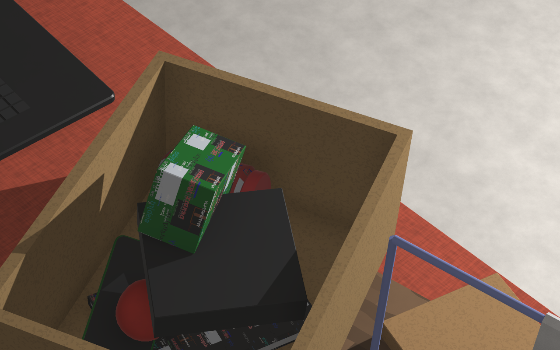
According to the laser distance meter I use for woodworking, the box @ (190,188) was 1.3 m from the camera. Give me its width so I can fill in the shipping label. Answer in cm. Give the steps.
Distance from the camera ≈ 130.0 cm (given)
Edge pixels: (155, 174), (219, 199)
Apparent size = √((219 − 155)² + (199 − 174)²) = 69 px
Focal length ≈ 1310 px
Real size = distance from the camera × apparent size / focal length = 130.0 × 69 / 1310 = 6.8 cm
